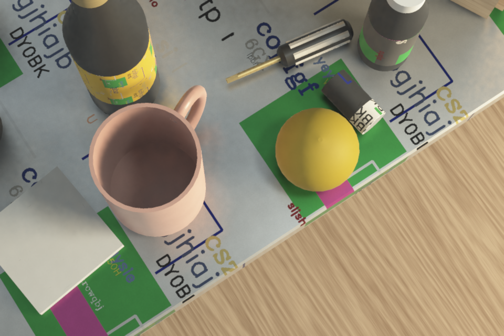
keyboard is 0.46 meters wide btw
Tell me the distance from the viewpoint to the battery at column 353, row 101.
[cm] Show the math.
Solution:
Physical size ≈ 2.5 cm
Edge pixels: (341, 112), (364, 90)
Size in pixels = √((364 - 341)² + (112 - 90)²) = 32 px
Focal length ≈ 1070 px
Depth = focal length × physical size / size in pixels = 1070 × 2.5 / 32 = 83.6 cm
